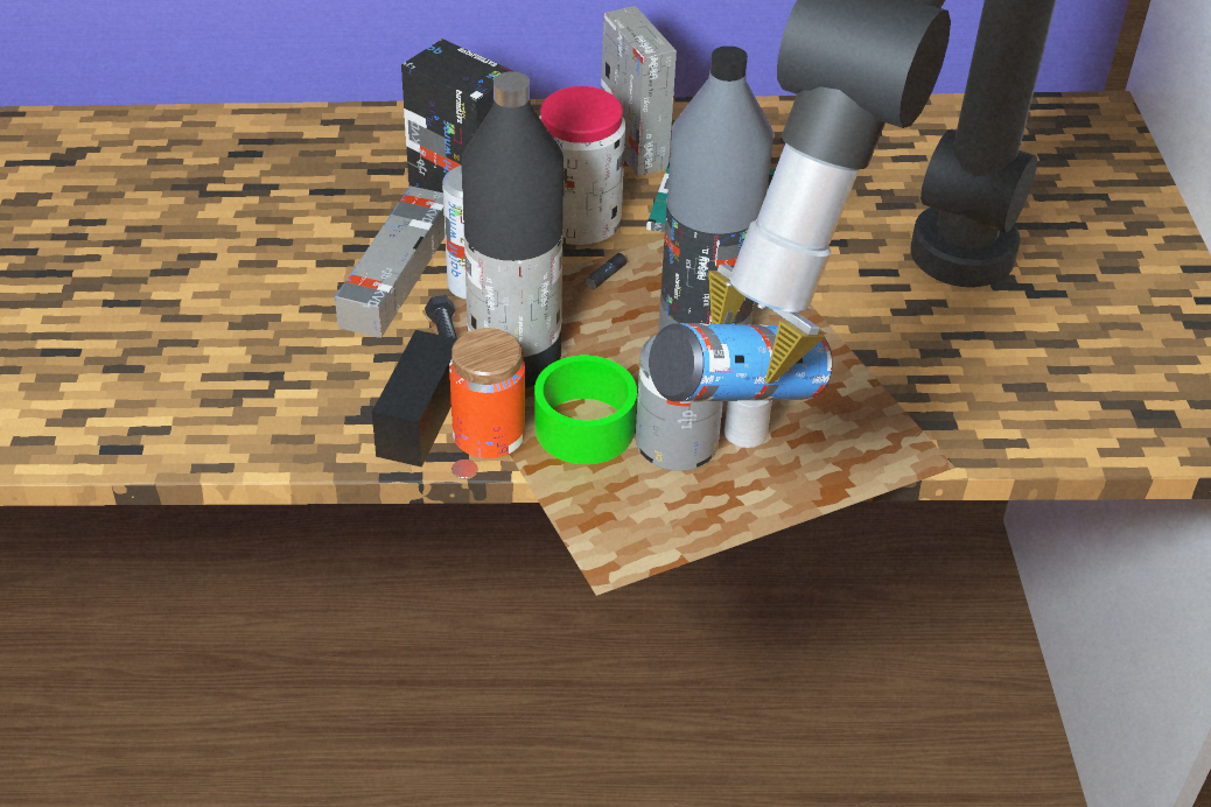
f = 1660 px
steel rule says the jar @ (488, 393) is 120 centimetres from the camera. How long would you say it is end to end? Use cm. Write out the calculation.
Depth ≈ 120.0 cm (as stated)
Endpoints: (487, 328), (487, 457)
Apparent span = 457 - 328 = 129 px
True span = depth × apparent span / focal length = 120.0 × 129 / 1660 = 9.3 cm
